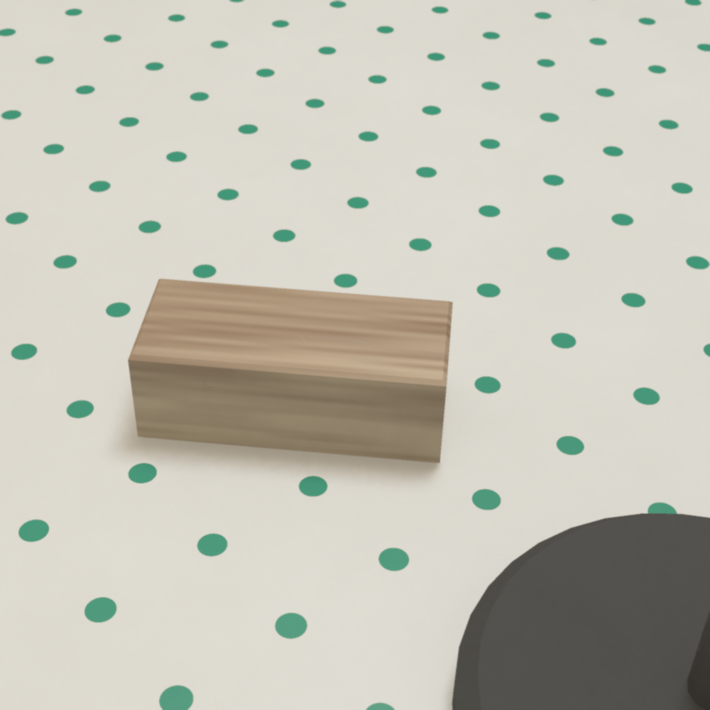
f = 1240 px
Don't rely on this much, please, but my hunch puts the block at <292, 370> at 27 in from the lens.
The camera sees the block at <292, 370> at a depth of 13.6 in.
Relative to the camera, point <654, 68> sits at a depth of 21.9 in.
